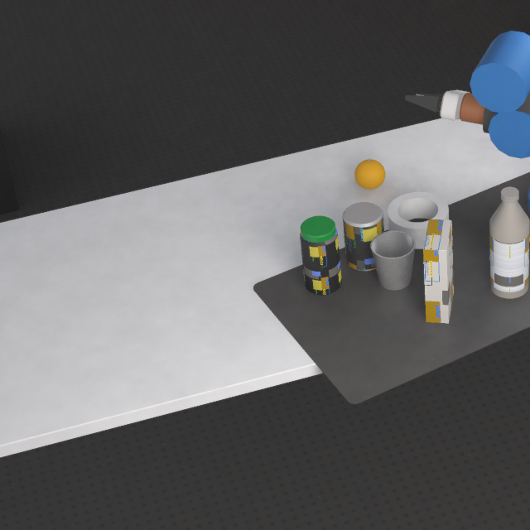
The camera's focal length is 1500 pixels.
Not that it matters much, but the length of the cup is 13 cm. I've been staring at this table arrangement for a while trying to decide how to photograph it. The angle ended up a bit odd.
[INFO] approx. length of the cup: 13 cm
